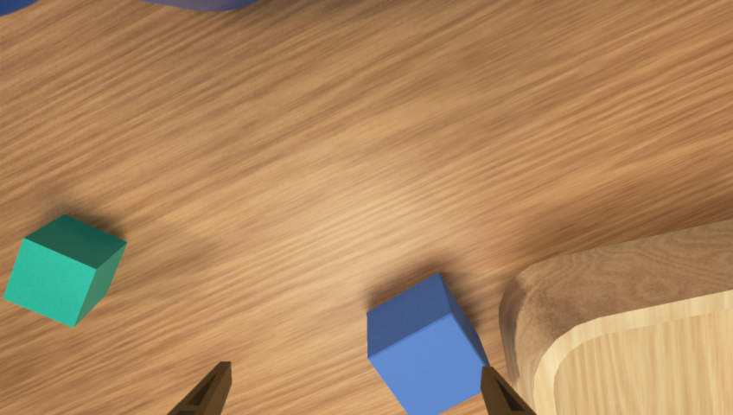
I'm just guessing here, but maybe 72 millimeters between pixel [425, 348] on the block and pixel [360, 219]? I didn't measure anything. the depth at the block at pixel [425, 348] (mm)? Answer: 195 millimeters.
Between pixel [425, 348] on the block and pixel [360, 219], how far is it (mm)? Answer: About 58 millimeters.
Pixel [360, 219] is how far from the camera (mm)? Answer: 218 millimeters, roughly.
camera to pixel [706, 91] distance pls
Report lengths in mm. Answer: Roughly 203 millimeters.
